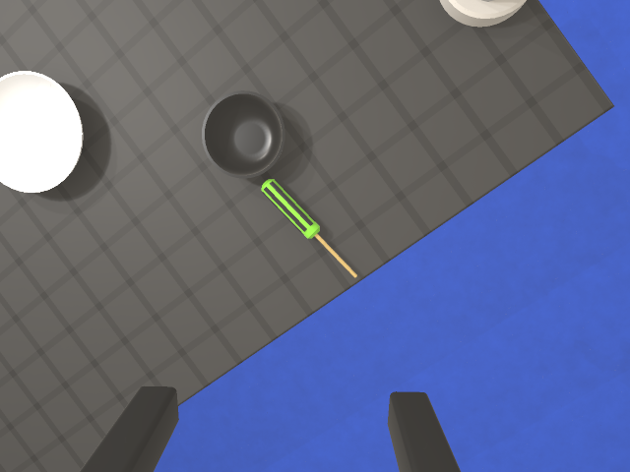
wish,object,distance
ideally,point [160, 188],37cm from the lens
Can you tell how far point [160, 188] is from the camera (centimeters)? It's roughly 42cm from the lens.
